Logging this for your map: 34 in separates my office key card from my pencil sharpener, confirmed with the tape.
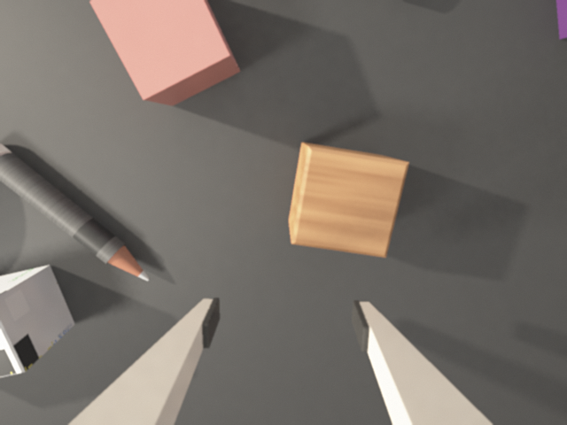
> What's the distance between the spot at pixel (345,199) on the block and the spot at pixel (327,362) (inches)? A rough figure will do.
~4 in
